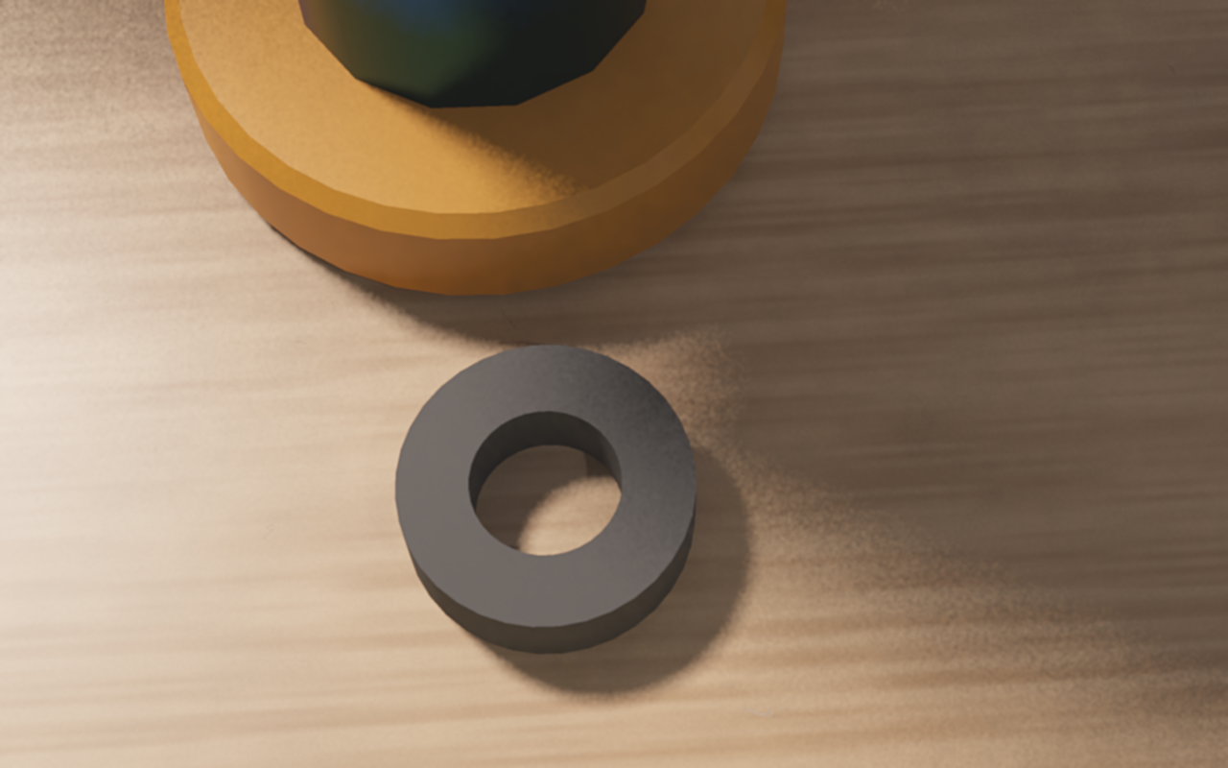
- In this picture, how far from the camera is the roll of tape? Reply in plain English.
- I'd estimate 46.1cm.
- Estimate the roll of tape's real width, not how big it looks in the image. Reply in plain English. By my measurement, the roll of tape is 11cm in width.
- Based on your figure, 11cm.
